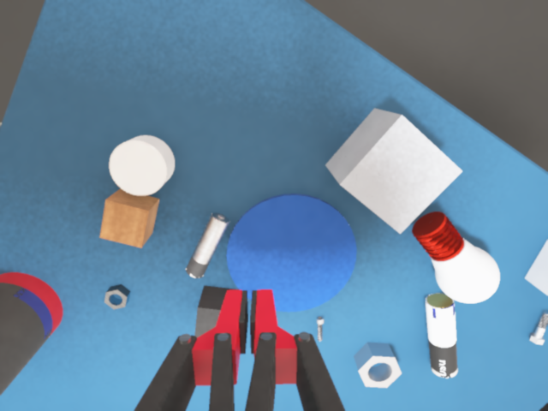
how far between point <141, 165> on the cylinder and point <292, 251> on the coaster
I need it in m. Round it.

About 0.12 m.

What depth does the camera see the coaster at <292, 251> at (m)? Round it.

About 0.27 m.

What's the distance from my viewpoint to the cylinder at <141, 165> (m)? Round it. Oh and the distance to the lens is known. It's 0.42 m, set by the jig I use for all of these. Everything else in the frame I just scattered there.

0.42 m.

